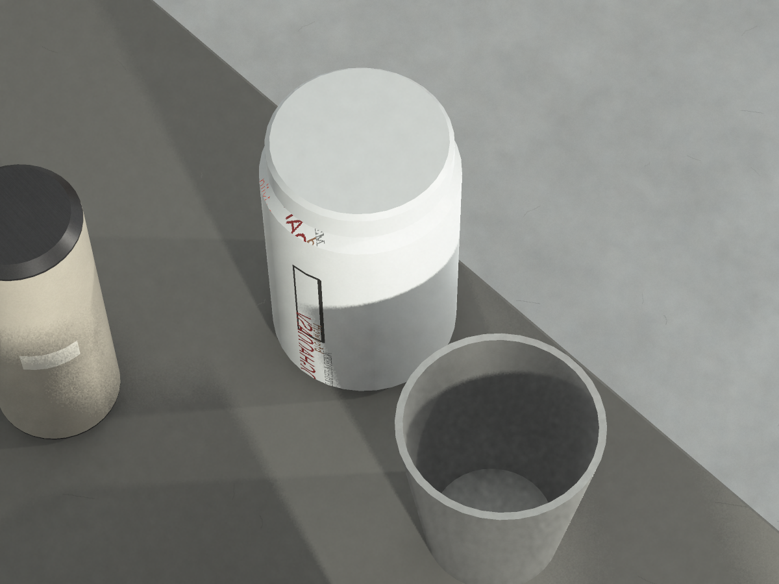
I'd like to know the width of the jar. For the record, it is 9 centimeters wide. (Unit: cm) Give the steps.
Actual span = 9.0 cm (from the question)
No estimate is needed, so the answer is 9.0 cm.
